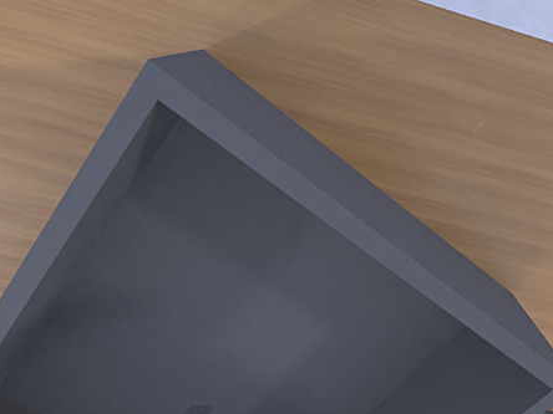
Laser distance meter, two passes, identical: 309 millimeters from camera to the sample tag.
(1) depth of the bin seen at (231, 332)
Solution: 205 millimeters
